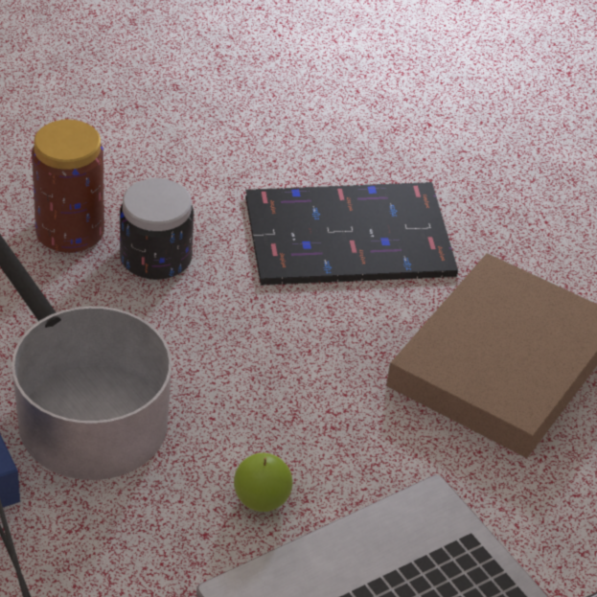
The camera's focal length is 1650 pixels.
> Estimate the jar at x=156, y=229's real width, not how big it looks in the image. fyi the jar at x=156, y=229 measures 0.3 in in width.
It looks closer to 0.3ft, so I'd double-check that 0.3 in.
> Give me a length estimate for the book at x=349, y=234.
0.8ft
